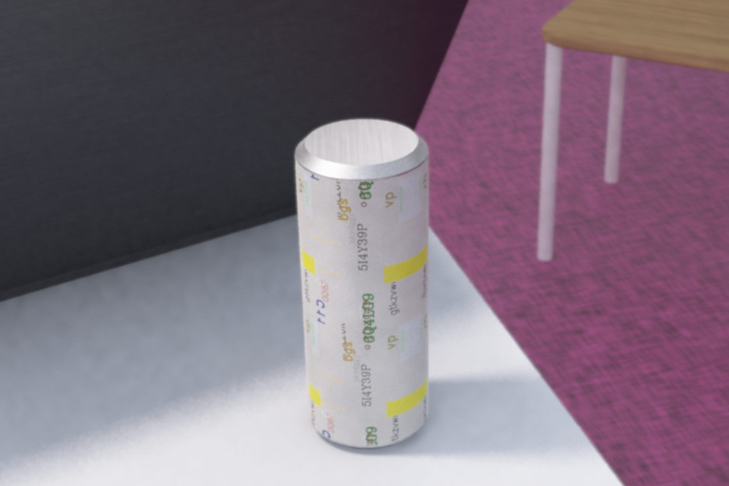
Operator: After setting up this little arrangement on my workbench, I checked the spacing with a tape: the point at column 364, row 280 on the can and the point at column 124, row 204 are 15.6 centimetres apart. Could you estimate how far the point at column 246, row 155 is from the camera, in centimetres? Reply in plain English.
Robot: 57 cm from the camera.
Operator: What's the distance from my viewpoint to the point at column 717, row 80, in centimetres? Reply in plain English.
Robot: The depth is 274.8 cm.
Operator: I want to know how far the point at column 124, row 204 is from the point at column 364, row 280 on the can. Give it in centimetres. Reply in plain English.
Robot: It comes to 15.6 cm.
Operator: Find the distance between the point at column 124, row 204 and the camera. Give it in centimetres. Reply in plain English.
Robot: It's 55.4 cm away.
